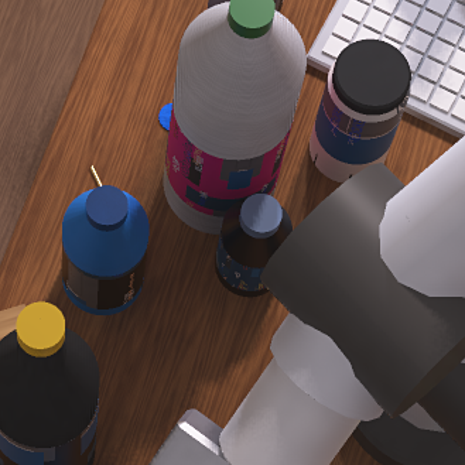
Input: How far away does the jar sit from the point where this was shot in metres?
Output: 1.49m
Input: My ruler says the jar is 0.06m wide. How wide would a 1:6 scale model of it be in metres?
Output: 0.01m
